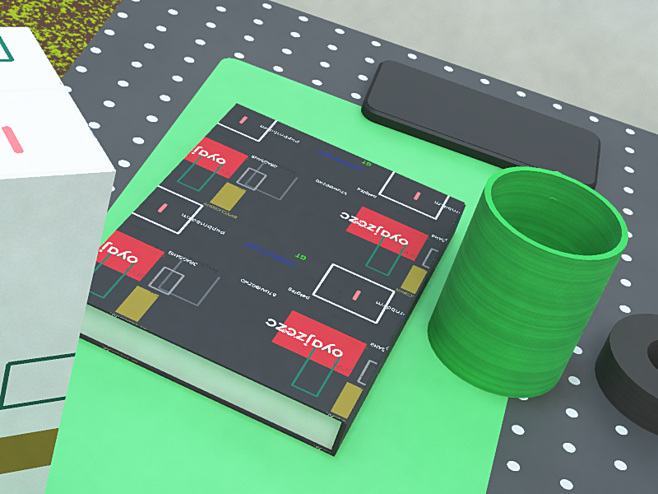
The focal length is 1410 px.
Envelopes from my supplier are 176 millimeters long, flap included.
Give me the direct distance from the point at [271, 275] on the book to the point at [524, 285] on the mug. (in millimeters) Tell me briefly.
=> Roughly 115 millimeters in a straight line.
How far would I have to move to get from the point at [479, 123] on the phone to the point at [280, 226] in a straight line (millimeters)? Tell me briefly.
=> Estimated: 204 millimeters.
